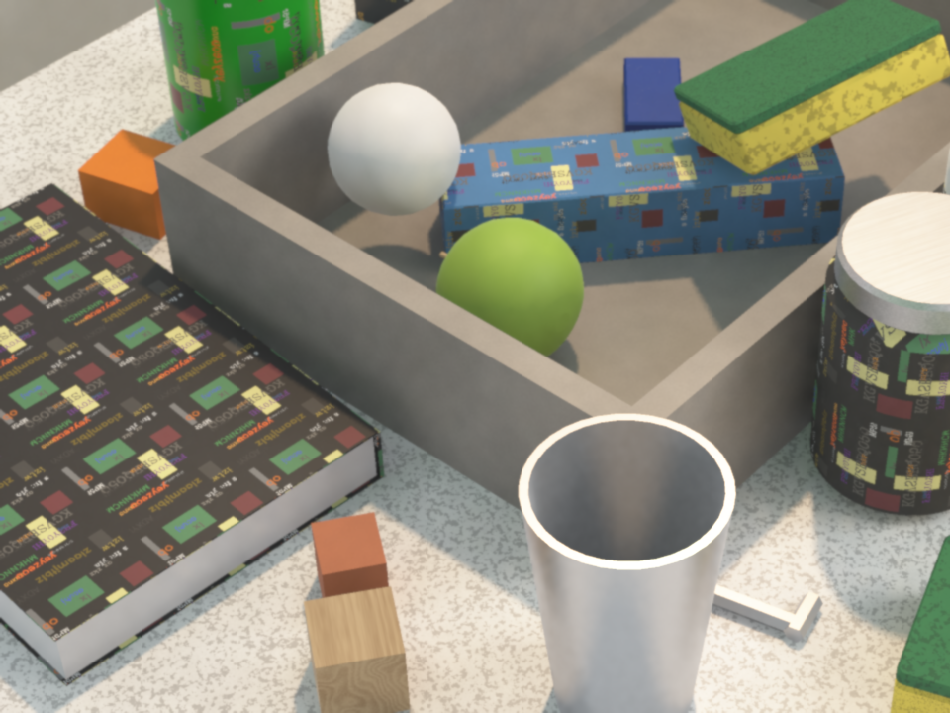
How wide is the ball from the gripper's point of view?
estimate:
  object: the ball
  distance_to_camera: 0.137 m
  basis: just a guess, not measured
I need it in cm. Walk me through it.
Depth ≈ 93.0 cm
Opposite edges: (347, 195), (440, 103)
Apparent size = √((440 − 347)² + (195 − 103)²) = 131 px
Focal length ≈ 2200 px
Real size = depth × apparent size / focal length = 93.0 × 131 / 2200 = 5.5 cm
